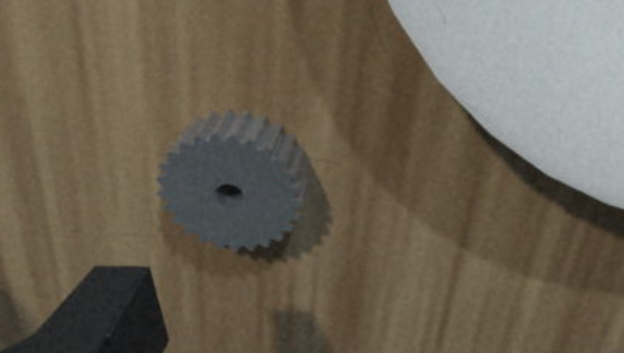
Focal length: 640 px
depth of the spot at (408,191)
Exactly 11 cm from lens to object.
11 cm
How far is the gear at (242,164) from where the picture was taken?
10.3 cm
